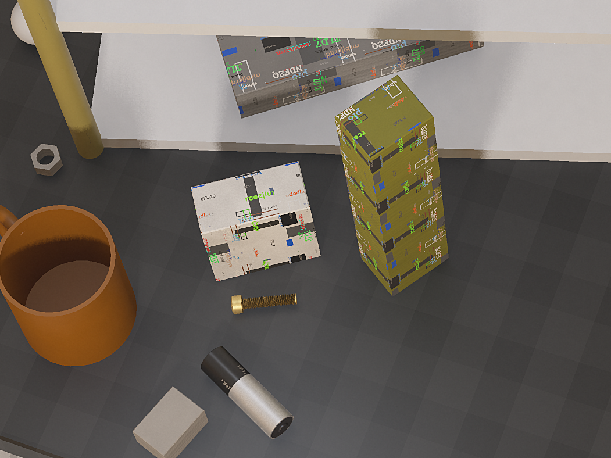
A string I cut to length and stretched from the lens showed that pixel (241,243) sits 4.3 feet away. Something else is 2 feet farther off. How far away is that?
6.3 feet
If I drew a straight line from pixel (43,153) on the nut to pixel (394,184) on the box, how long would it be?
0.9 feet
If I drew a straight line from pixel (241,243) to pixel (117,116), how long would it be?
0.4 feet
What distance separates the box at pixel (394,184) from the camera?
4 feet
